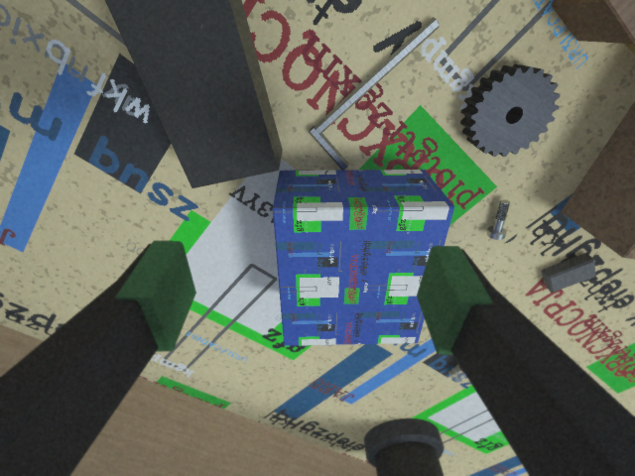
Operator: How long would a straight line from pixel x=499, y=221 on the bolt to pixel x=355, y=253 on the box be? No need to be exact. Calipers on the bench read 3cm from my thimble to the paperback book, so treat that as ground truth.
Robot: Pixel x=499, y=221 on the bolt and pixel x=355, y=253 on the box are 11cm apart.
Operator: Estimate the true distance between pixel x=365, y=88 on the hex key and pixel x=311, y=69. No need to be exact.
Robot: The distance from pixel x=365, y=88 on the hex key to pixel x=311, y=69 is 3cm.
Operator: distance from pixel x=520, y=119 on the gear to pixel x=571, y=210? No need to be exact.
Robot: Taking depth into account, pixel x=520, y=119 on the gear and pixel x=571, y=210 are 8cm apart.
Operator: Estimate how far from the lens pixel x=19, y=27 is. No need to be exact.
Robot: The range from the camera to pixel x=19, y=27 is 15cm.
